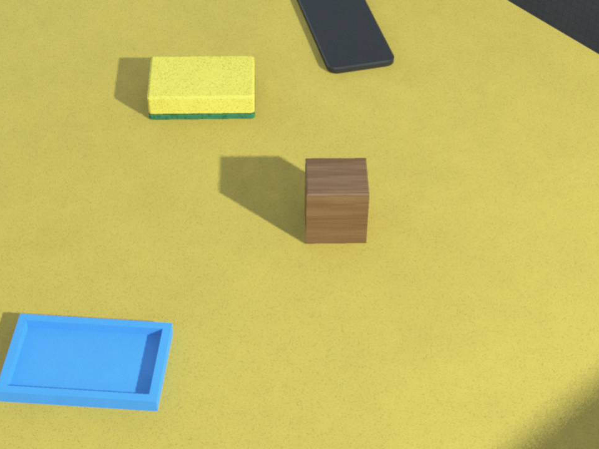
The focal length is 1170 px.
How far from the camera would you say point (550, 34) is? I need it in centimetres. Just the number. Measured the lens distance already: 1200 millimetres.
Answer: 120
